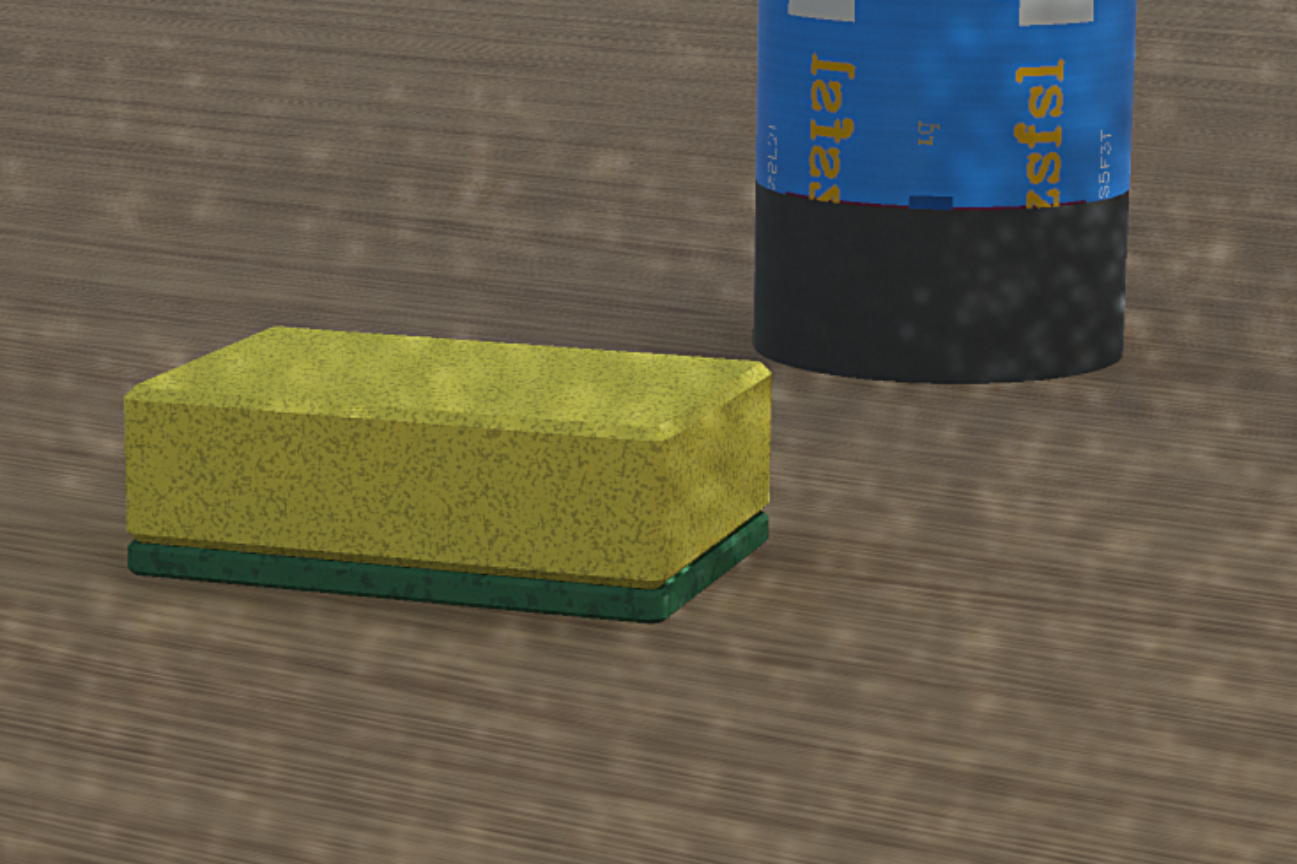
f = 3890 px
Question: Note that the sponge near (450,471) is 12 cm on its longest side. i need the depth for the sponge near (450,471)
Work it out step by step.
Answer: Real size ~ 12.0 cm (given)
Opposite edges: (126, 450), (768, 497)
Size in pixels = sqrt((768 - 126)**2 + (497 - 450)**2) = 644 px
Distance from the camera = focal length * real size / size in pixels = 3890 * 12.0 / 644 = 72.5 cm
